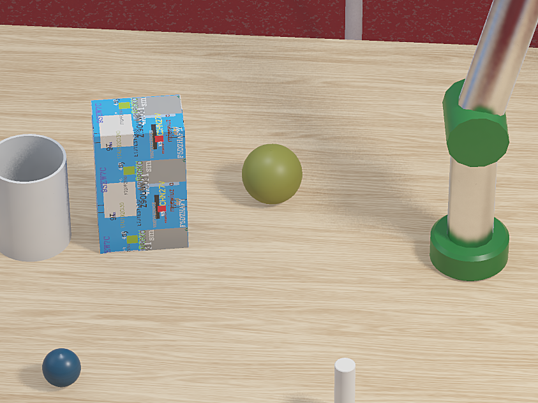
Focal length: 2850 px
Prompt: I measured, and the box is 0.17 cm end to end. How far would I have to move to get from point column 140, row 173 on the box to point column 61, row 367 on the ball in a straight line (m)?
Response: 0.24 meters.

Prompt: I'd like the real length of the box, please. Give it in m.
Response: About 0.17 meters, going by the photo. Is 0.17 cm a typo?

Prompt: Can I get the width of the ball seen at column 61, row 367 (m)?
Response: 0.04 meters.

